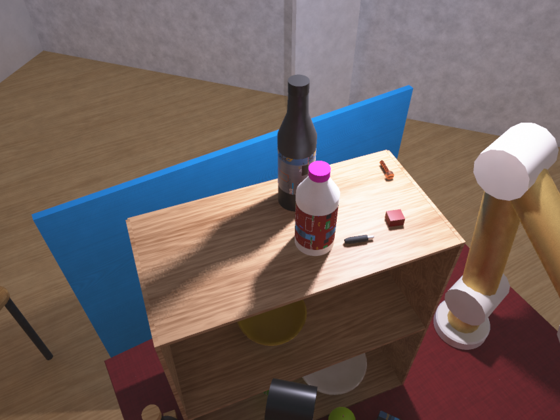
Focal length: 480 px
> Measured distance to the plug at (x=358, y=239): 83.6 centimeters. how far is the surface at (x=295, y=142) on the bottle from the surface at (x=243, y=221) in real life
I get 18.9 centimeters.
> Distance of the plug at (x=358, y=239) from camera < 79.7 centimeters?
no
